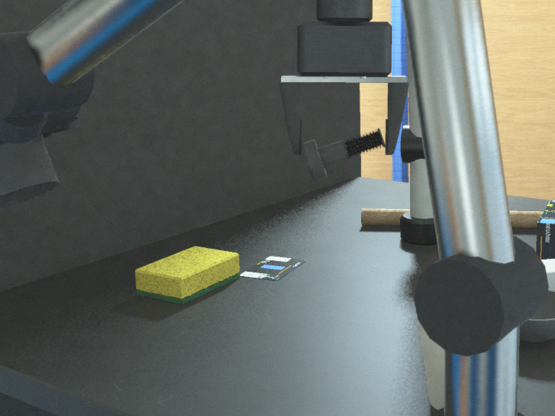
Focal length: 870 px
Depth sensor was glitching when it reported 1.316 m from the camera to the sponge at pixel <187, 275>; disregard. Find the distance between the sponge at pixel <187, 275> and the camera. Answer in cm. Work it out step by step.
True span ≈ 12.8 cm
Edge pixels: (138, 295), (238, 255)
Span in pixels = sqrt((238 - 138)^2 + (295 - 255)^2) = 108 px
Depth = focal length * true span / span in pixels = 870 * 12.8 / 108 = 103.1 cm
